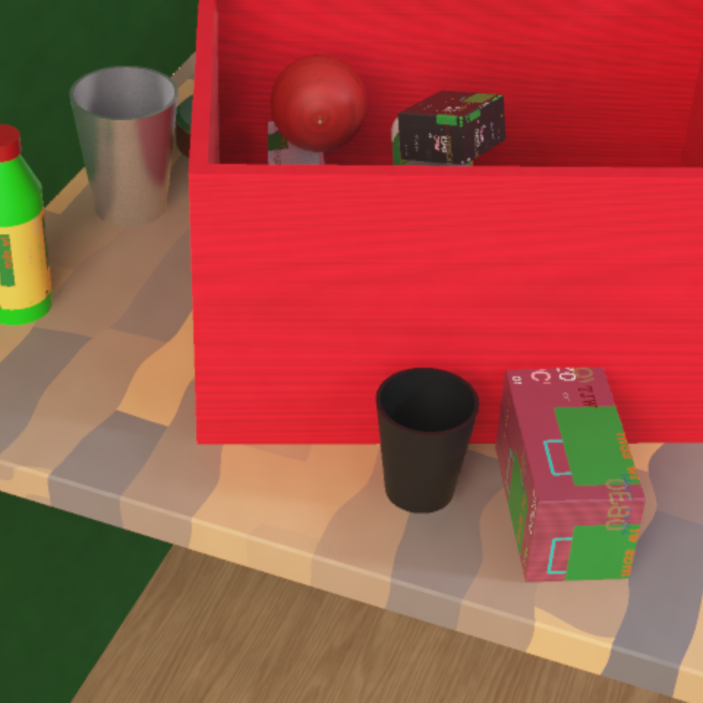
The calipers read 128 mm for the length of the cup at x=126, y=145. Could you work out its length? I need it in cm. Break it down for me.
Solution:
Physical span: about 12.8 cm (your figure)
Answer: 12.8 cm
